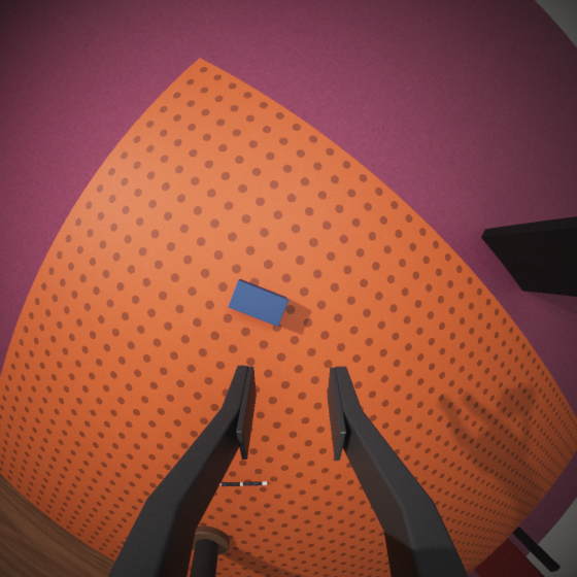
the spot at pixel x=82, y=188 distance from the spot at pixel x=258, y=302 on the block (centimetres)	123.9
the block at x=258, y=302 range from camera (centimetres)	37.5
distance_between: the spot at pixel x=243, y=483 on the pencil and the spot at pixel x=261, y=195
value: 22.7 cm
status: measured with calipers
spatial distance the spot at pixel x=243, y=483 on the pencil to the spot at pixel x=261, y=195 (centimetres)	22.7
